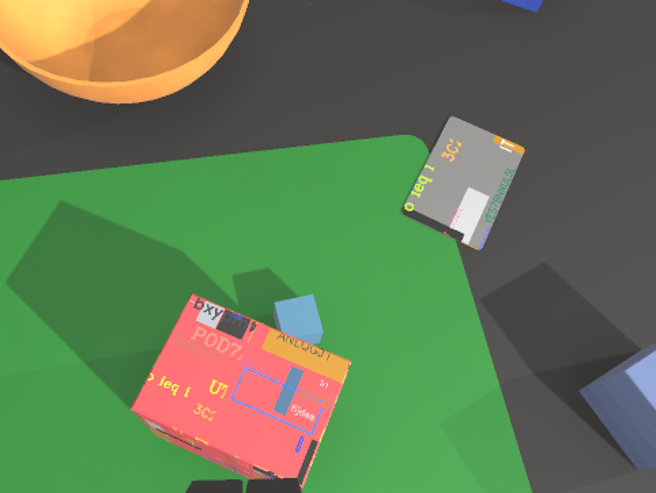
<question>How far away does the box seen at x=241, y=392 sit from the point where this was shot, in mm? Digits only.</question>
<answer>265</answer>
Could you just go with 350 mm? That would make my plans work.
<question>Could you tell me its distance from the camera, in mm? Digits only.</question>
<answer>265</answer>
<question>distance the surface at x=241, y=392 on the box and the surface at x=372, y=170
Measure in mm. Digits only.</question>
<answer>193</answer>
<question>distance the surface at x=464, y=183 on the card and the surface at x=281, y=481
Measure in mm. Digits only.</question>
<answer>321</answer>
